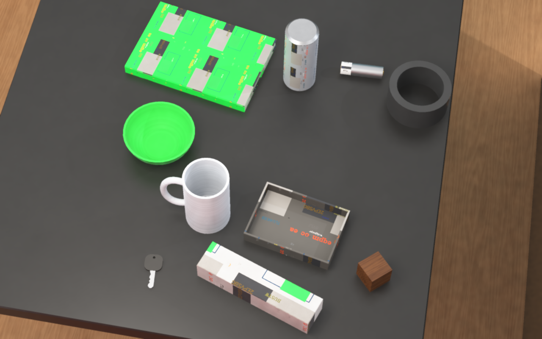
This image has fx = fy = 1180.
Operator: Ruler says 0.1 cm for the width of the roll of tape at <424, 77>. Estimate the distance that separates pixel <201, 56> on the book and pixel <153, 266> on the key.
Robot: 0.38 m
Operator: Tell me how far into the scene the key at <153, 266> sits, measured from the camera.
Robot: 1.78 m
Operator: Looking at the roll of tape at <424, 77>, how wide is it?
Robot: That 0.1 cm doesn't fit this picture. I'd estimate 0.1 m.
